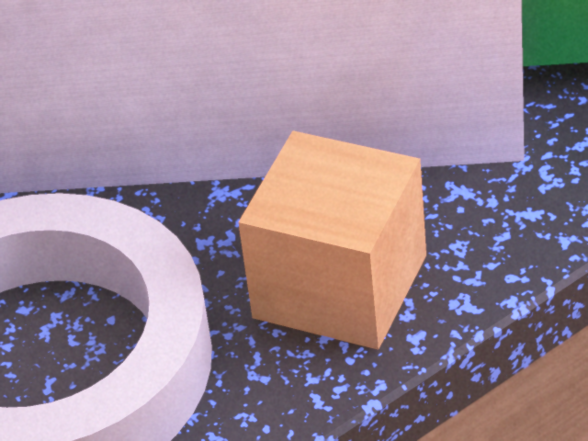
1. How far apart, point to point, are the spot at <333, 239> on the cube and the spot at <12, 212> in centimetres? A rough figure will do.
12 cm or so.
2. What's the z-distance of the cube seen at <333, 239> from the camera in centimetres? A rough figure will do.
Looks like 69 cm.
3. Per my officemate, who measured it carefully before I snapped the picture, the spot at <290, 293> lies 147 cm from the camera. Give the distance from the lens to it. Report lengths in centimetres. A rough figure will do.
Based on your figure, 147 cm.
